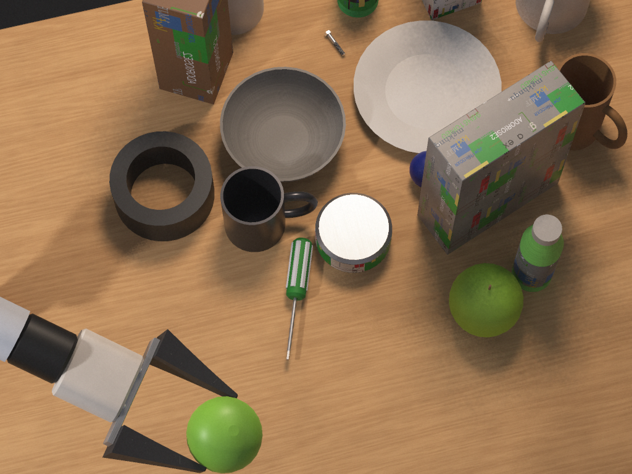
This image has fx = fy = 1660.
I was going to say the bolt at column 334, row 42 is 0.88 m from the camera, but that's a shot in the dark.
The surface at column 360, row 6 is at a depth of 1.94 m.
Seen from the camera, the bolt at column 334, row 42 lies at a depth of 1.94 m.
